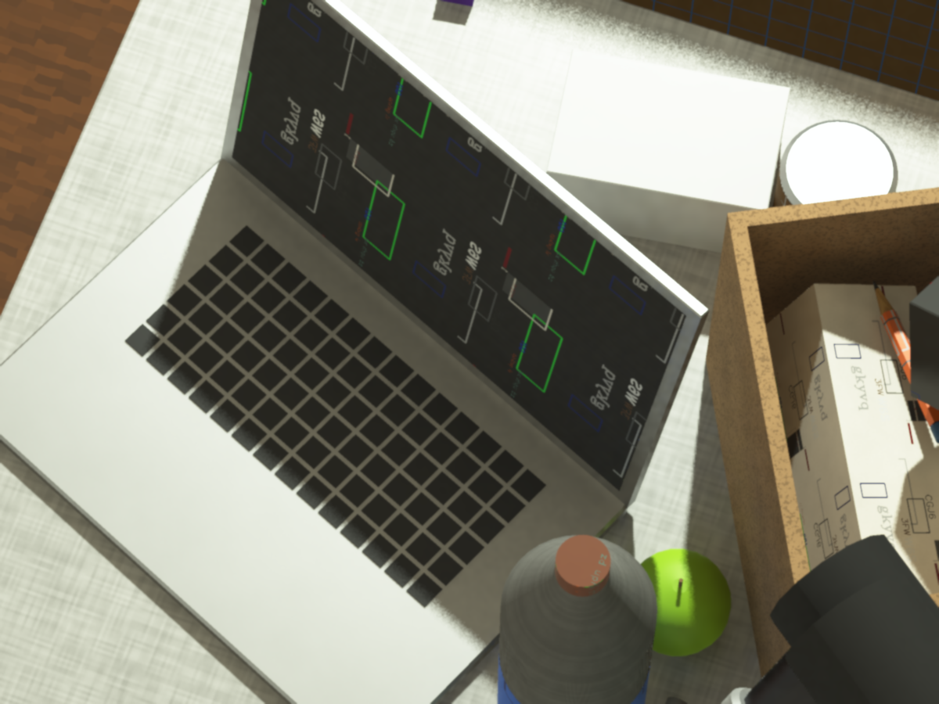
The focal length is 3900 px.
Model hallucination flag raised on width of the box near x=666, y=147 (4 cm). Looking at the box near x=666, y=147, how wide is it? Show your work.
Distance from the camera ≈ 247.4 cm
Edges: (554, 133), (774, 173)
Apparent size = √((774 − 554)² + (173 − 133)²) = 224 px
Actual size = distance from the camera × apparent size / focal length = 247.4 × 224 / 3900 = 14.2 cm
